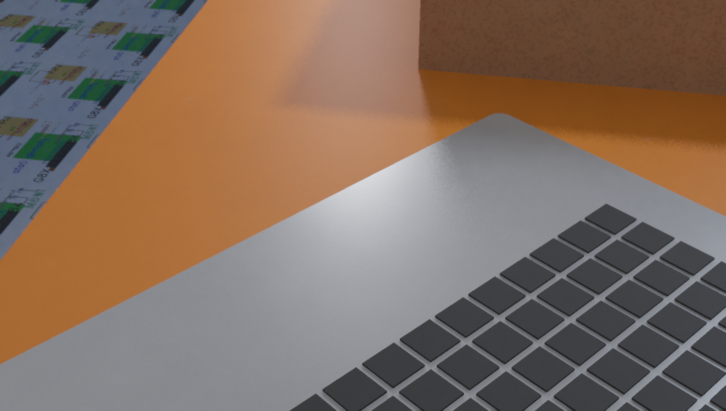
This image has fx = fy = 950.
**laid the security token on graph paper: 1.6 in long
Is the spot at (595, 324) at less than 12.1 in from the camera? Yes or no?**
no

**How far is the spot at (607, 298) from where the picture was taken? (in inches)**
about 14.8 in

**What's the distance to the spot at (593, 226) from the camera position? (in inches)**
about 16.4 in

